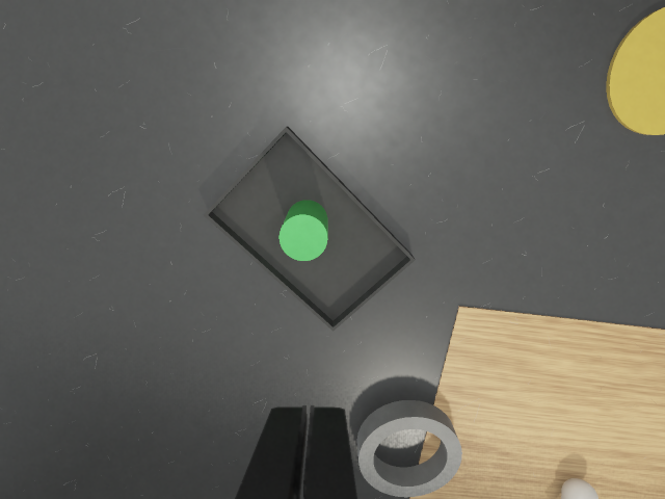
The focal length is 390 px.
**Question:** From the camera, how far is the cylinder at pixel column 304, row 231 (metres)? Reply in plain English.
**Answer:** I'd say 0.284 m.

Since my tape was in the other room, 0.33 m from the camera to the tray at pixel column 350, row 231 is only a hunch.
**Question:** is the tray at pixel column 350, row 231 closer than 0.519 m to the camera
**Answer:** yes

